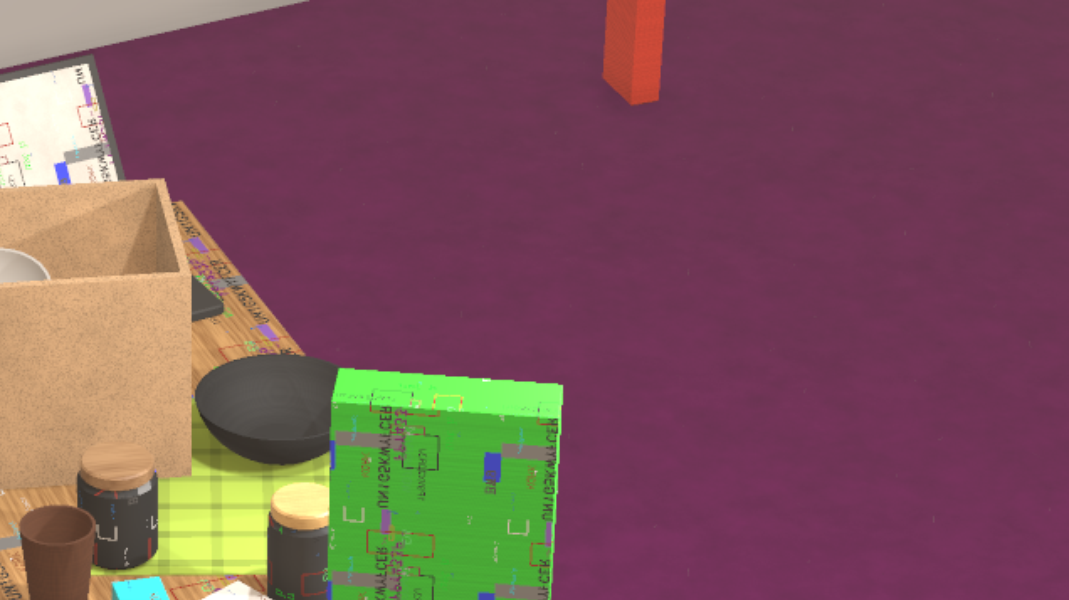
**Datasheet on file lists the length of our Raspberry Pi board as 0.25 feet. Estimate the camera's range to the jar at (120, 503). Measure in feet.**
12 feet

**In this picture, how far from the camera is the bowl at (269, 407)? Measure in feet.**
12.9 feet

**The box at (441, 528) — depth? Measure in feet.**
11.4 feet

